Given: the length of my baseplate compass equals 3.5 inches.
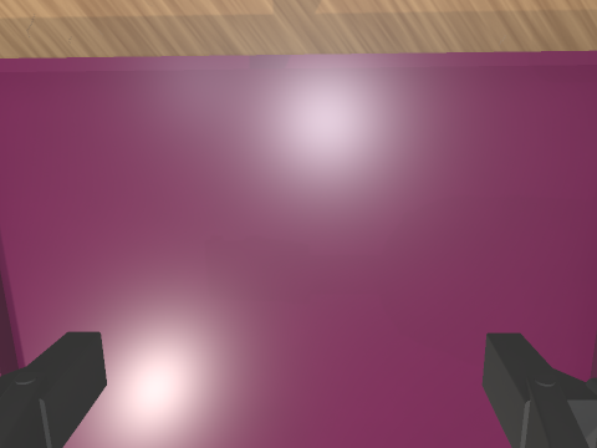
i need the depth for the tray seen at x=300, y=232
10 inches, roughly.
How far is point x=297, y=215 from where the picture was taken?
That's 9.9 inches.
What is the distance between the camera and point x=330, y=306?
Around 10.4 inches.
